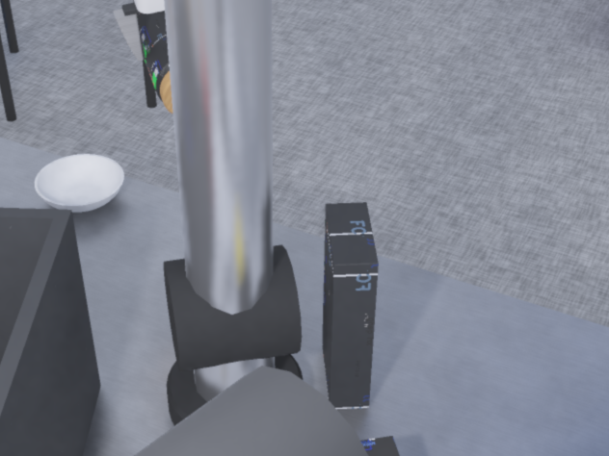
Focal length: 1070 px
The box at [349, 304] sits 94.6 cm from the camera.
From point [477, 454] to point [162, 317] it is 36.2 cm.
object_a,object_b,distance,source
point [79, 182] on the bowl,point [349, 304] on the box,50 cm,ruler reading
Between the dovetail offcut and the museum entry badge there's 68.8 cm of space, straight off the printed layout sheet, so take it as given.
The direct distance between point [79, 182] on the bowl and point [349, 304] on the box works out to 50 cm.
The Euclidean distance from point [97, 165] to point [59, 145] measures 152.4 cm.
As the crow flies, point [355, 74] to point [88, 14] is 89.9 cm.
